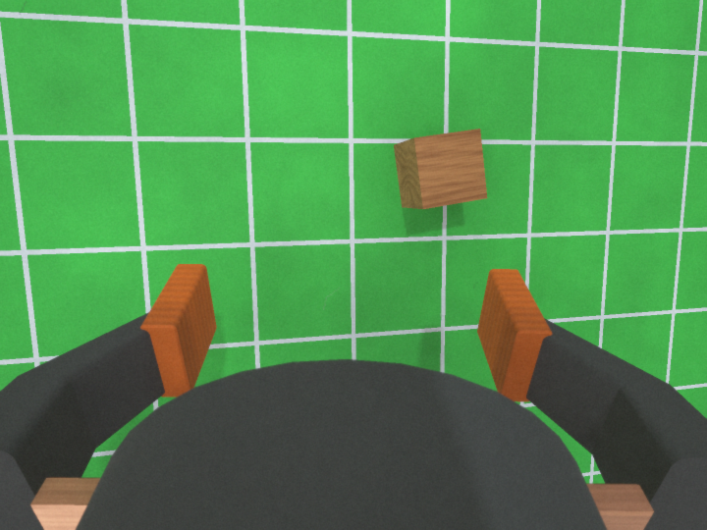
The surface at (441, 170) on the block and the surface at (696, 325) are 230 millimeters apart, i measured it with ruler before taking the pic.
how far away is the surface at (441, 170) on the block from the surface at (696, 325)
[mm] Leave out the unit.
230
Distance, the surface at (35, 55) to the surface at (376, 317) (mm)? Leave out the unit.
215
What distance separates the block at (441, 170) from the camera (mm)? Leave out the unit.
239
